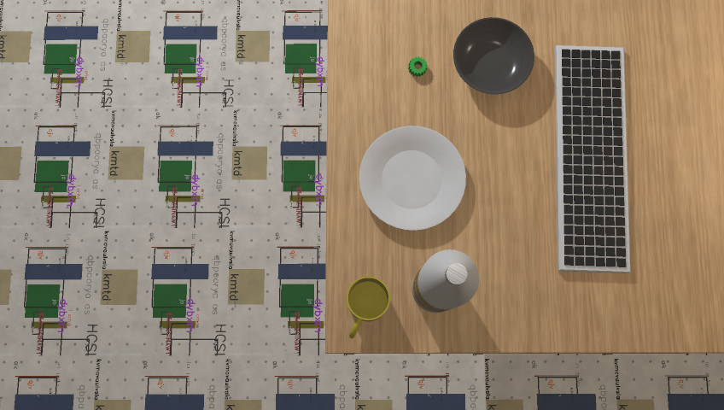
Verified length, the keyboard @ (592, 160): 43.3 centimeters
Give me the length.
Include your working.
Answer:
Real size = 43.3 cm (from the question)
No estimate is needed, so the answer is 43.3 cm.
